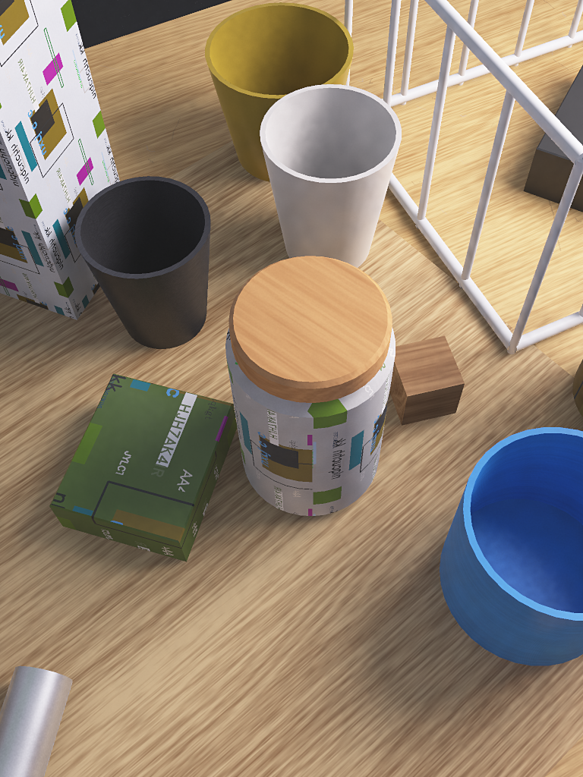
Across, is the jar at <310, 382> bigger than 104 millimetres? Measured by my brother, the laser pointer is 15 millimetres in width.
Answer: No
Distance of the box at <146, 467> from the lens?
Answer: Roughly 424 millimetres.
